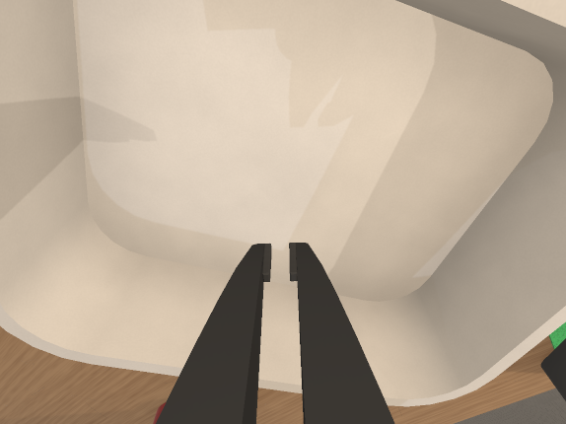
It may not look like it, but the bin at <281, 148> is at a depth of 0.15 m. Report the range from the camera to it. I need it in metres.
0.15
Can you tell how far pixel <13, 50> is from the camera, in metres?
0.097
